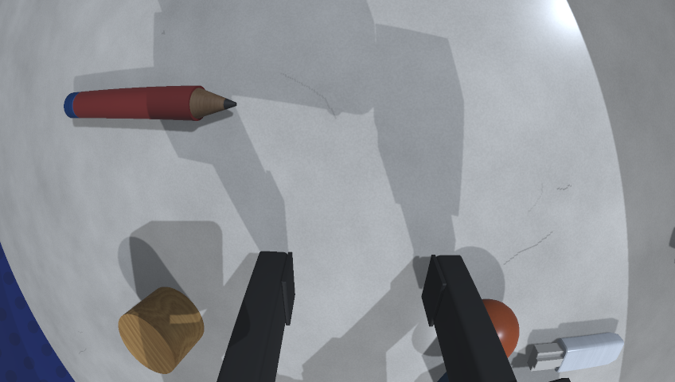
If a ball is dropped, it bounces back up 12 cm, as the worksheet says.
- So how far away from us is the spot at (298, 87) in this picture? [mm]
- 116 mm
